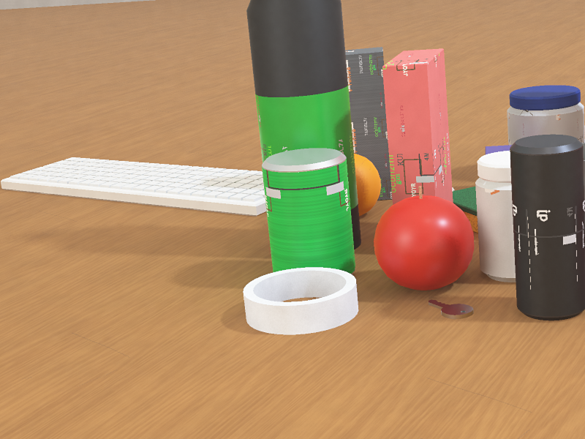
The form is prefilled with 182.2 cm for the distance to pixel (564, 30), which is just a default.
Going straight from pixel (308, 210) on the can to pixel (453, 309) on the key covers 15.4 cm.
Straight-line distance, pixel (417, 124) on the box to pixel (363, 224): 17.9 cm.
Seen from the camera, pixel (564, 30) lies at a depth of 251 cm.
